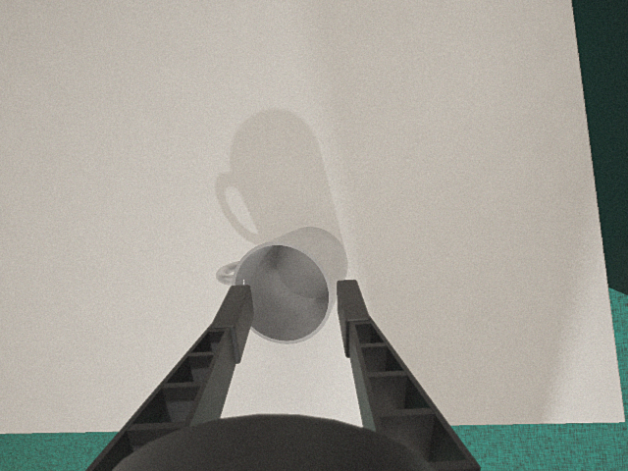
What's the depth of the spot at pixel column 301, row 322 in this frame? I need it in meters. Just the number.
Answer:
0.275
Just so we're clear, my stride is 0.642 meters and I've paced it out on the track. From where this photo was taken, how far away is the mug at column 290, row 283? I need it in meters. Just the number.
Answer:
0.343
